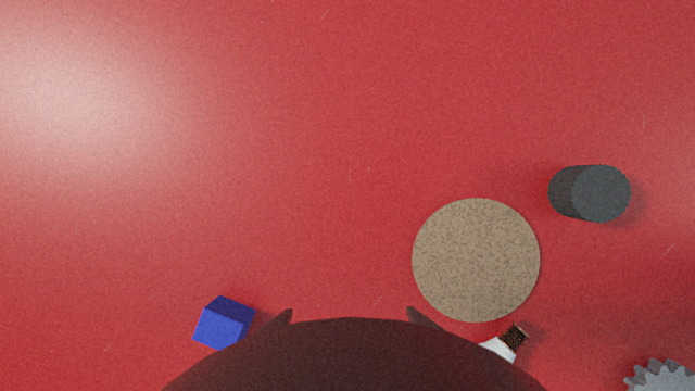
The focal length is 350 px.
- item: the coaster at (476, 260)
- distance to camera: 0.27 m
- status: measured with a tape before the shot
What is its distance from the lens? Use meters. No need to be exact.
0.27 m
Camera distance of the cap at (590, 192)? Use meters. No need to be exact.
0.24 m
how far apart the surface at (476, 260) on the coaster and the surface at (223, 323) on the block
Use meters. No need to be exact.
0.19 m
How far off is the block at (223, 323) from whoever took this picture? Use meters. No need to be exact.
0.25 m
